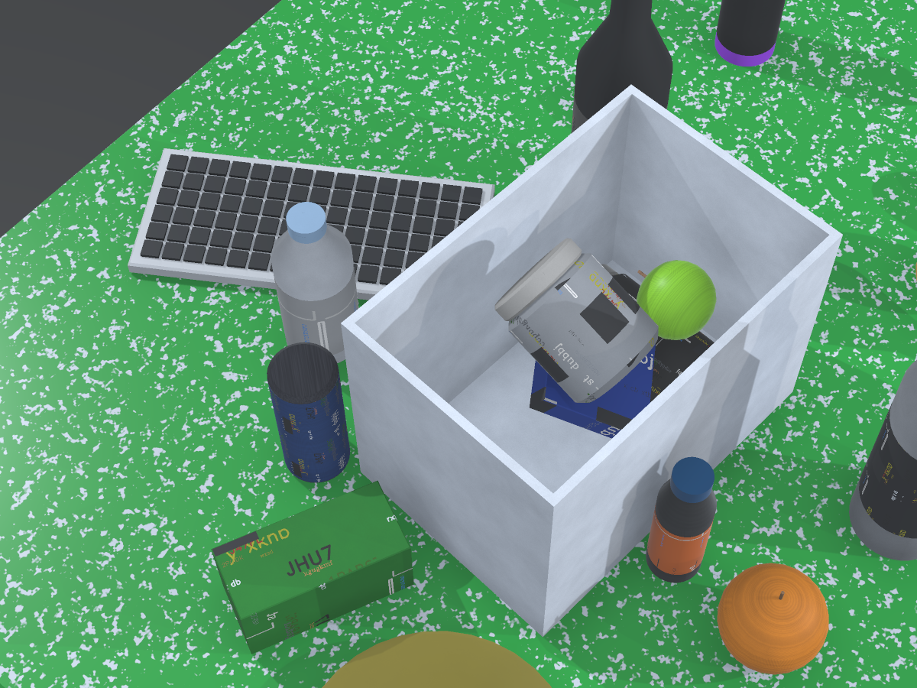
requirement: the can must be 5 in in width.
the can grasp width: 2 in
